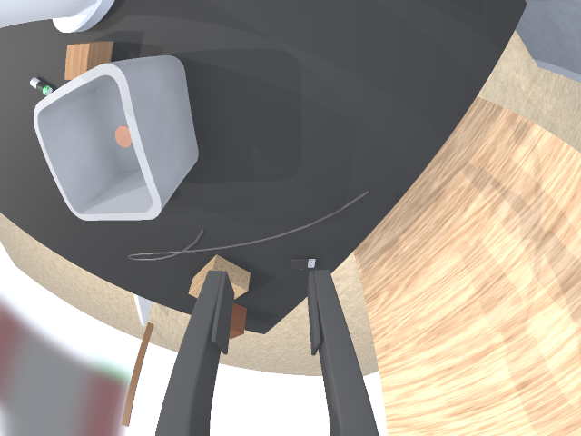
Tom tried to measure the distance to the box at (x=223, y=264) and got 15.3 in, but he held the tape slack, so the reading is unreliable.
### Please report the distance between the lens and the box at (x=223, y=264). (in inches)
11 in

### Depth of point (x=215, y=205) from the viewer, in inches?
9.2 in

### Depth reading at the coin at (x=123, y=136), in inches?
6.8 in

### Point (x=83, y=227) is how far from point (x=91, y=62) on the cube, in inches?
10.5 in

